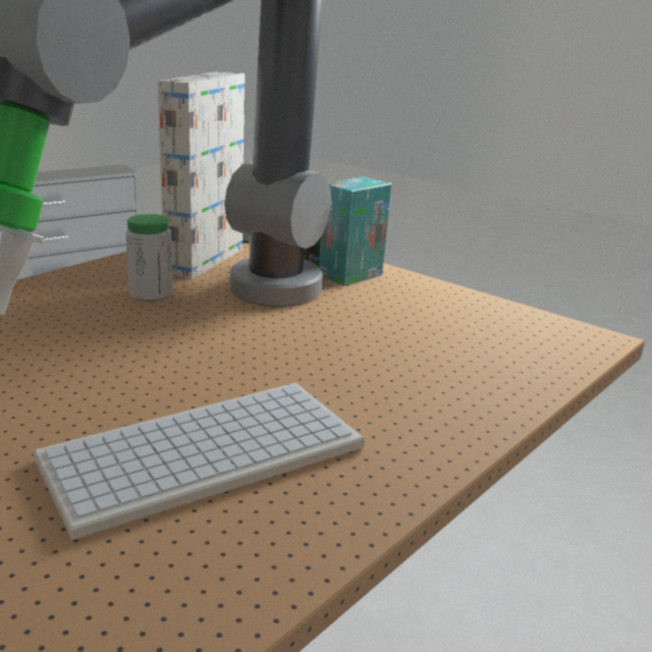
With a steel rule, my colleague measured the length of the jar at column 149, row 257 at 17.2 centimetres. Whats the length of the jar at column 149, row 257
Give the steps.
Actual size = 17.2 cm (your figure)
Answer: 17.2 cm
